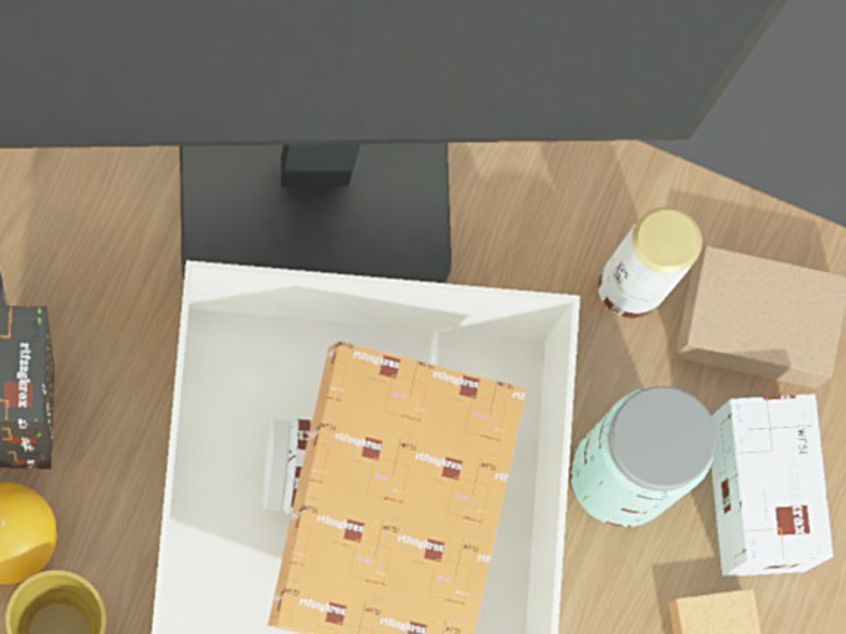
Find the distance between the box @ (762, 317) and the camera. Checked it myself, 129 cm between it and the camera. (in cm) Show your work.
Depth = 129.0 cm (your figure)
There's nothing to calculate: the depth is 129.0 cm.
